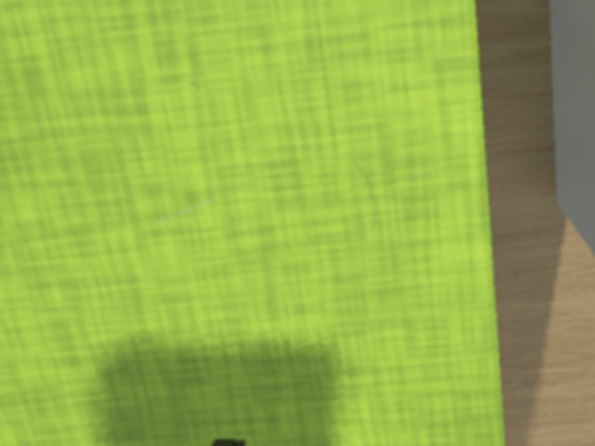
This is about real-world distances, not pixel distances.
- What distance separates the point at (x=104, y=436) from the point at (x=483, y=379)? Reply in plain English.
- Roughly 12.7 cm in a straight line.
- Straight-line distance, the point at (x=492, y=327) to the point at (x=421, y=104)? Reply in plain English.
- Looks like 7.2 cm.
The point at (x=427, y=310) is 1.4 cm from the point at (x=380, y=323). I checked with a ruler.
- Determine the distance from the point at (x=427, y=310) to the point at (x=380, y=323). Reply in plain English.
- Straight line: 1.4 cm.
